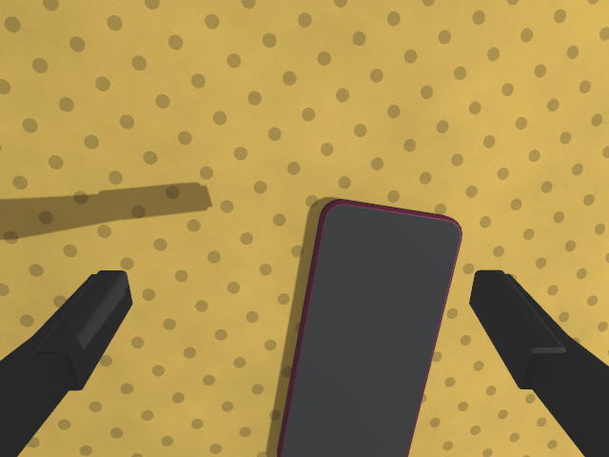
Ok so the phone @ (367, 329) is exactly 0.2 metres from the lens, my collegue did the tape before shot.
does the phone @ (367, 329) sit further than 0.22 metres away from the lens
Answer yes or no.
no
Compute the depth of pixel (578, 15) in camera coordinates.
That's 0.19 metres.
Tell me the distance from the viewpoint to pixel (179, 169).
It's 0.18 metres away.
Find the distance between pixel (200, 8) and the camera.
Depth: 0.17 metres.
